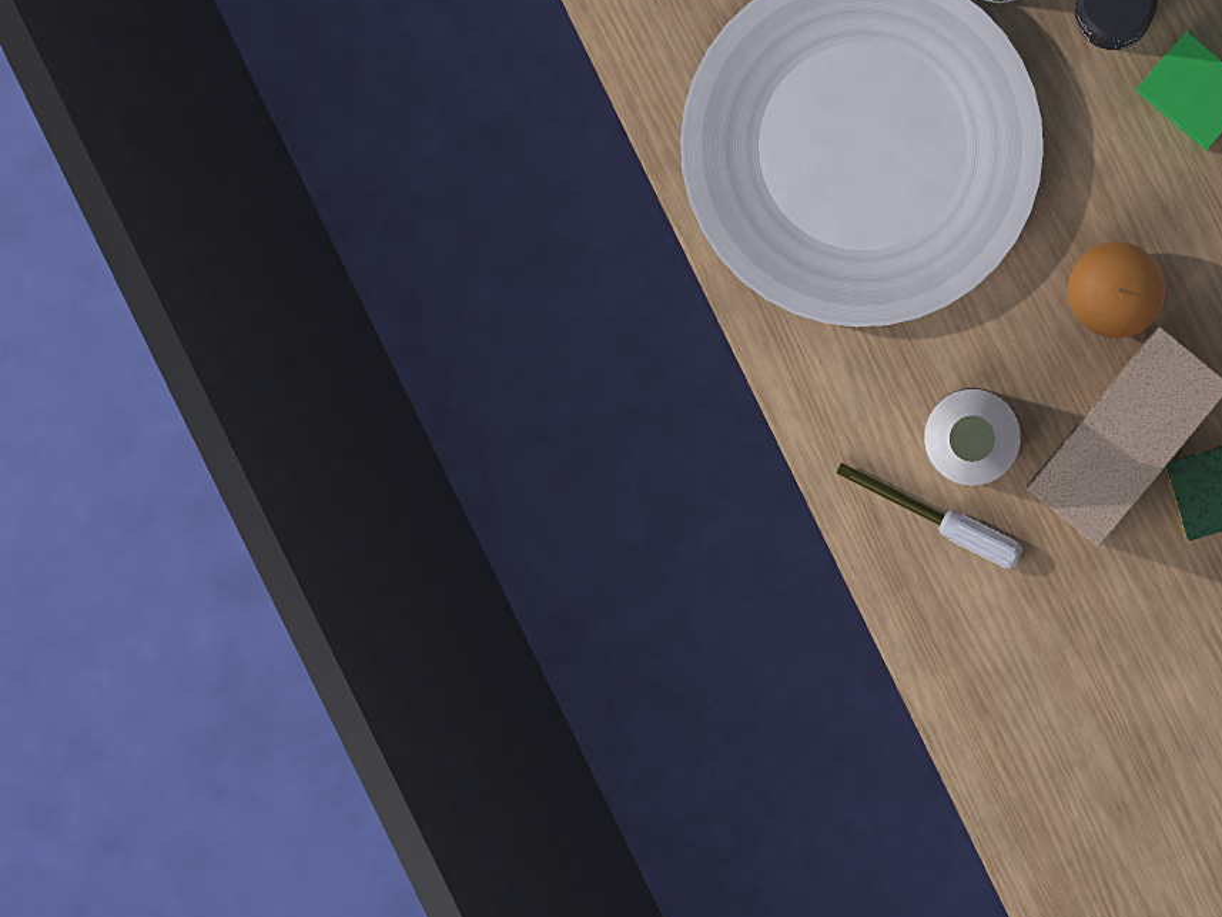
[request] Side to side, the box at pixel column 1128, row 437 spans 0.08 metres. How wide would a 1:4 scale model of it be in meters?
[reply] 0.02 metres
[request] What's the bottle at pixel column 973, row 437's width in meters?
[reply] 0.08 metres
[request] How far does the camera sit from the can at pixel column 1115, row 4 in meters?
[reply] 4.7 metres
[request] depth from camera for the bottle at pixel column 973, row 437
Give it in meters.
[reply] 4.66 metres
